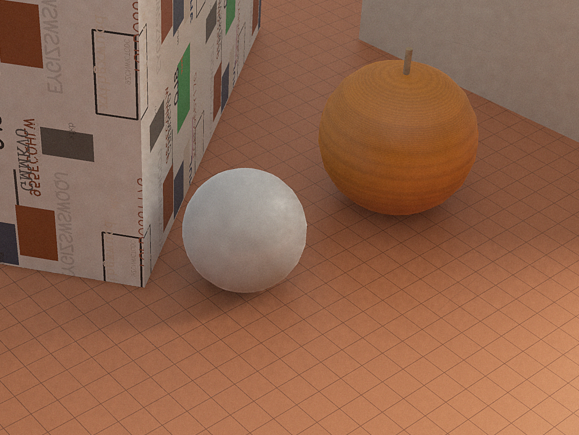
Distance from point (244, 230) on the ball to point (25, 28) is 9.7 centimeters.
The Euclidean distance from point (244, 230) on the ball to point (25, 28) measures 9.7 centimeters.
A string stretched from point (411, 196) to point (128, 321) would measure 11.5 centimeters.
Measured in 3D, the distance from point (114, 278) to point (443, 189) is 12.7 centimeters.
